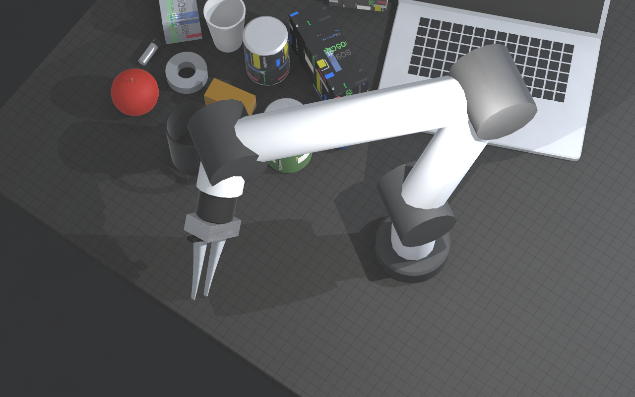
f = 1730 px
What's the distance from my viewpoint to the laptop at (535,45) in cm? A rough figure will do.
It's 291 centimeters away.
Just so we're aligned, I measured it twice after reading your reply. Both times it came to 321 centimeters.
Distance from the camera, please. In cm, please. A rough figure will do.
The answer is 321 centimeters.
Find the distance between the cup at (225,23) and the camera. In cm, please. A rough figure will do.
It's 323 centimeters away.
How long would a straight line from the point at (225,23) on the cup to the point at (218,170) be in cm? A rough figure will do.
I get 58 centimeters.
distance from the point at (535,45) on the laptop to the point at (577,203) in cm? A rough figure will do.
32 centimeters
